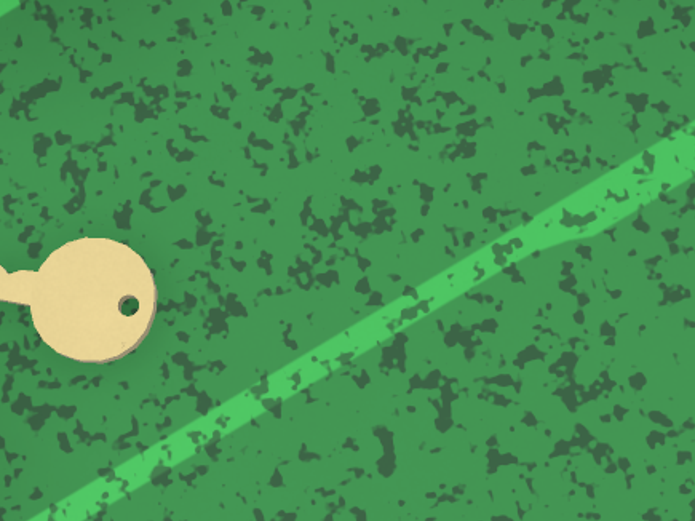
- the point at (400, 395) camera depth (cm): 27.9
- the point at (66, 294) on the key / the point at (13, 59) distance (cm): 4.9
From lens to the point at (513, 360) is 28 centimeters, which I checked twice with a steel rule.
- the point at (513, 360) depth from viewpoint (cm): 28
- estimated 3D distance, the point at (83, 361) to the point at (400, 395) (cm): 5.9
